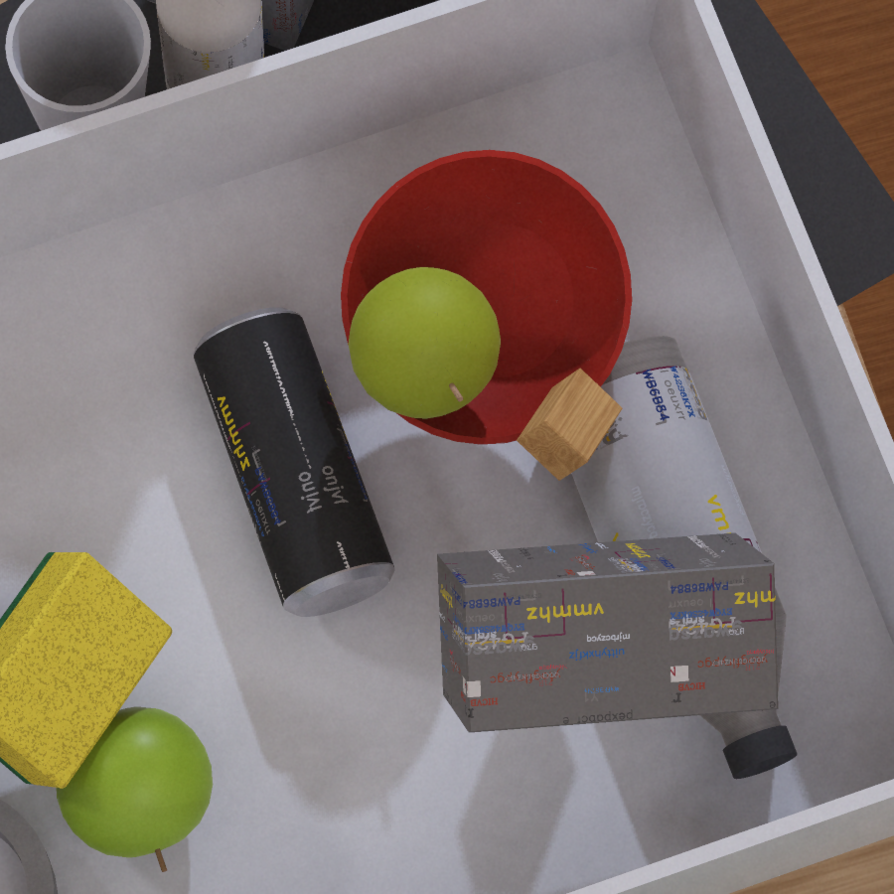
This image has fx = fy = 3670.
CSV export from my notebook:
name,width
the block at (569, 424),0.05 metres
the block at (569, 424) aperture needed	0.05 metres
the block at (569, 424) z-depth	1.87 metres
